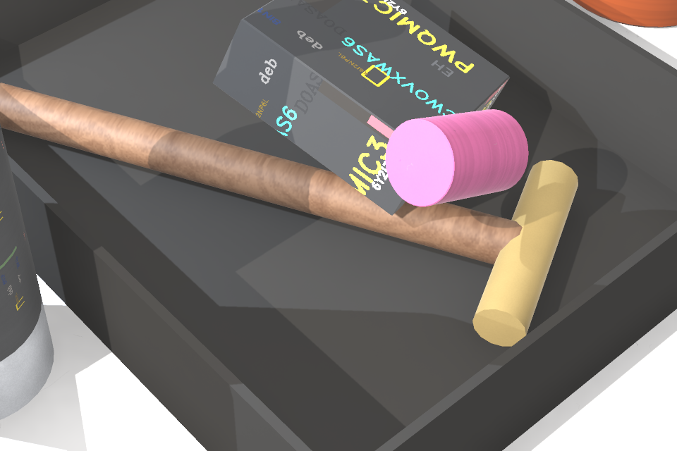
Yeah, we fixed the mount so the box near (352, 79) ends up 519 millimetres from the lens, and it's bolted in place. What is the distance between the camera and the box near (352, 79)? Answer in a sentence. The depth is 519 millimetres.
